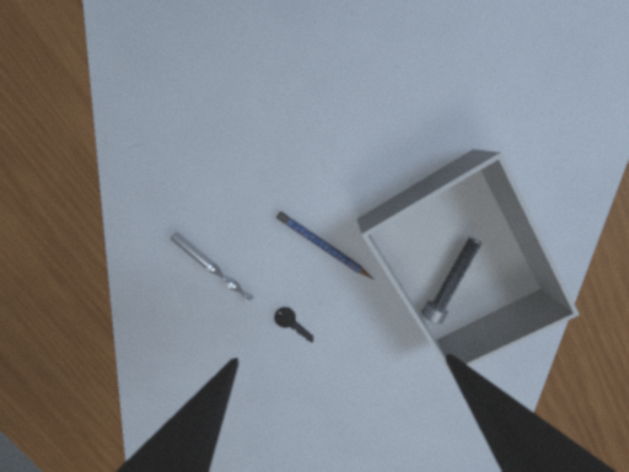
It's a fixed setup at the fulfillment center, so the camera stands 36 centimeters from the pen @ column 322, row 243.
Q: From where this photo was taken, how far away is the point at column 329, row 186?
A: Approximately 35.1 centimeters.
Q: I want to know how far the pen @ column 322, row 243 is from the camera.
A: 36 centimeters.
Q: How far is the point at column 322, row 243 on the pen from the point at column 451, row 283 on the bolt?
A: Approximately 14.2 centimeters.
